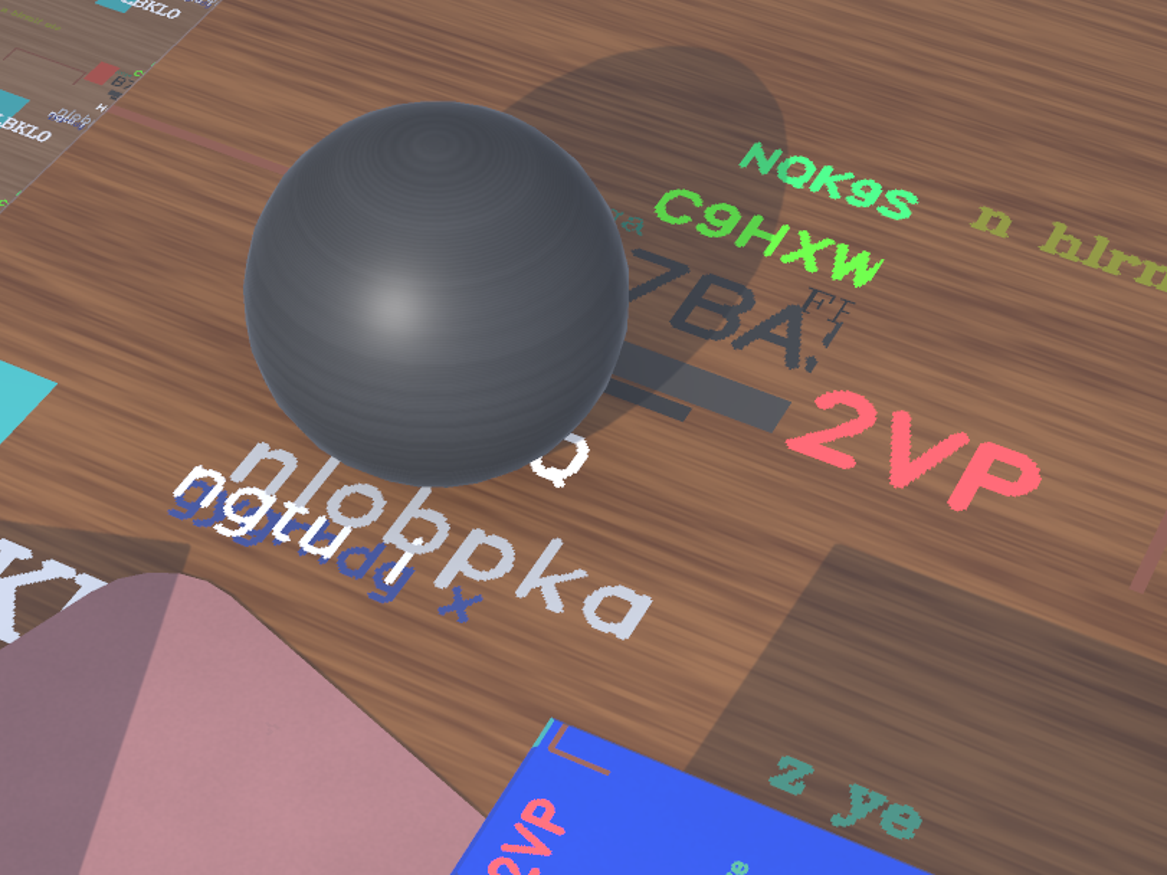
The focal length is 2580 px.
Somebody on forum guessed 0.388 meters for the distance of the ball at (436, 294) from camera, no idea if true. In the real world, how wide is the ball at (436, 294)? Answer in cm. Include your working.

Depth ≈ 37.1 cm
Edges: (243, 294), (628, 294)
Size in pixels = 628 − 243 = 385 px
Actual size = depth × size in pixels ÷ focal length = 37.1 × 385 ÷ 2580 = 5.5 cm
